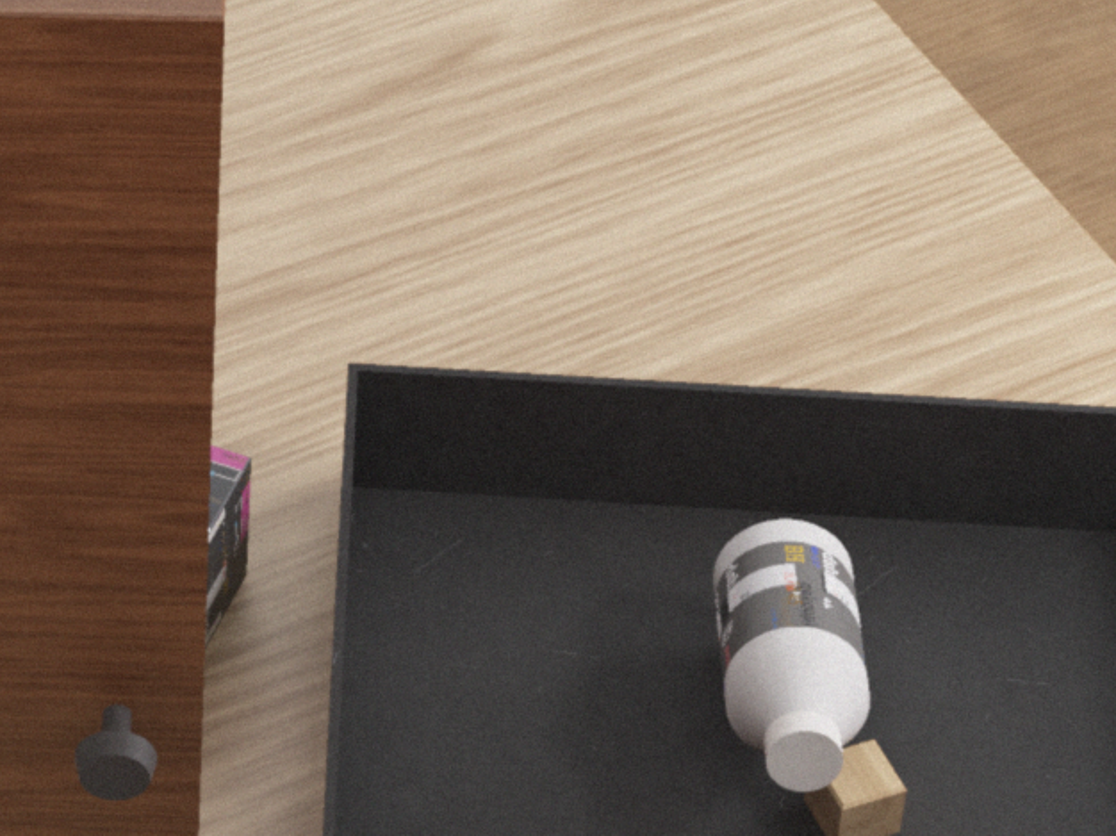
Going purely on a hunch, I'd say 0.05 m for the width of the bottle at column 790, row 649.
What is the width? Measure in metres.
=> 0.06 m.
